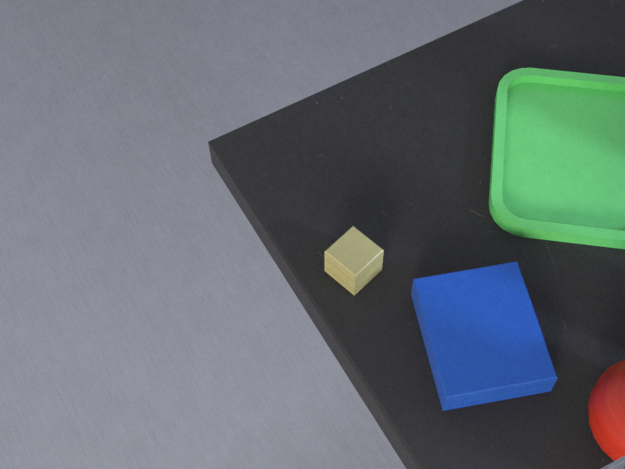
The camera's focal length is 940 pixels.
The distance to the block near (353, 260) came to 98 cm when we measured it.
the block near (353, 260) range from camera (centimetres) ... 98
